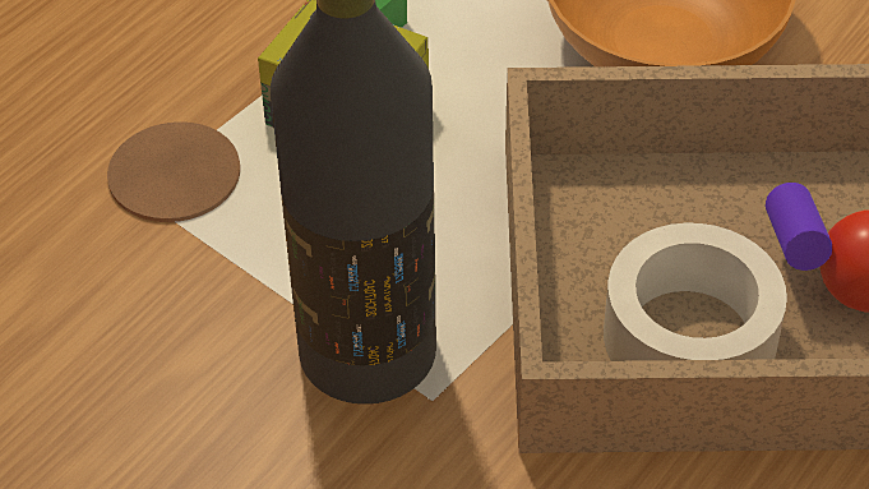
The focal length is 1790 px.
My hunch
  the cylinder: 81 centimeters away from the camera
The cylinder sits 112 centimeters from the camera.
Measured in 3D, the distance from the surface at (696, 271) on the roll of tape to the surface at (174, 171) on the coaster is 37 centimeters.
